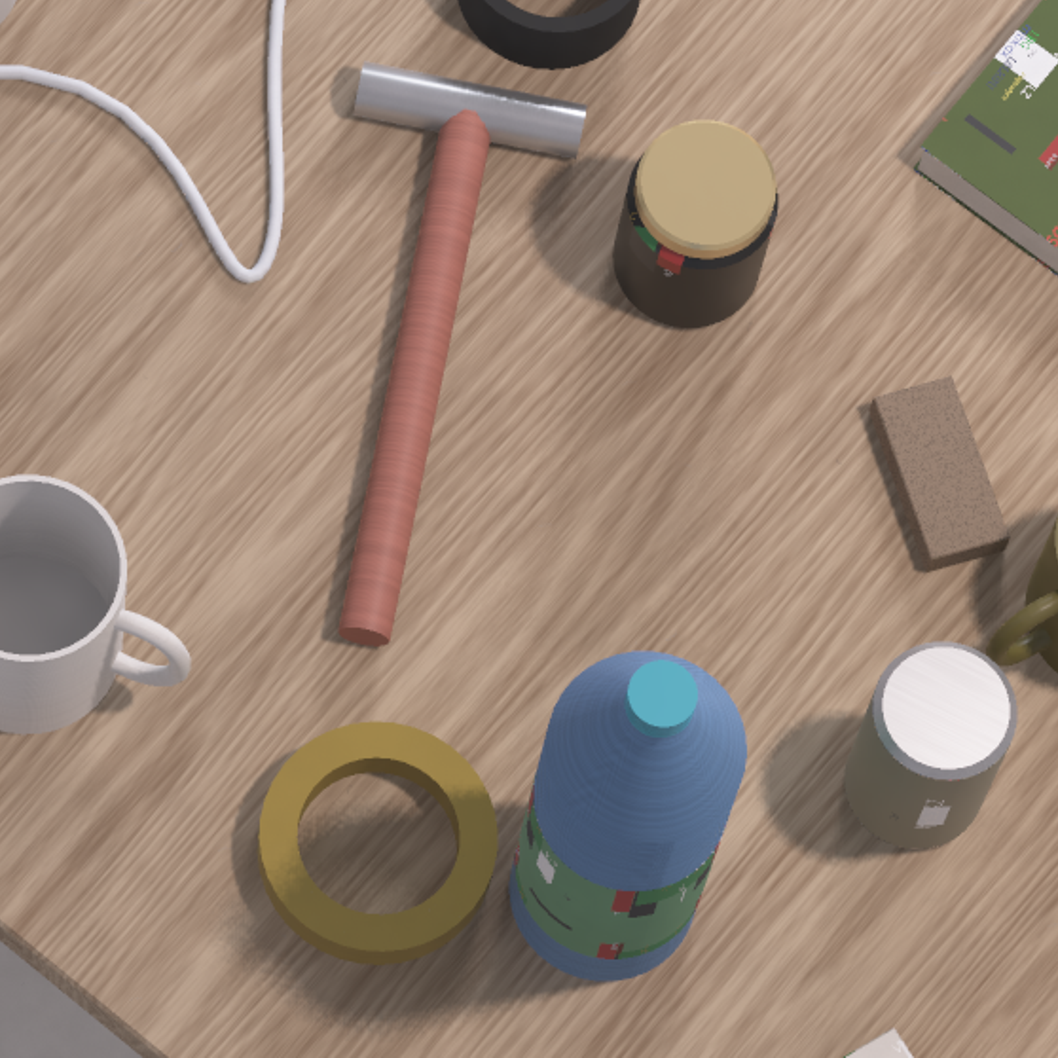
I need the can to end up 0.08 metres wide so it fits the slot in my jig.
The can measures 0.06 metres across.
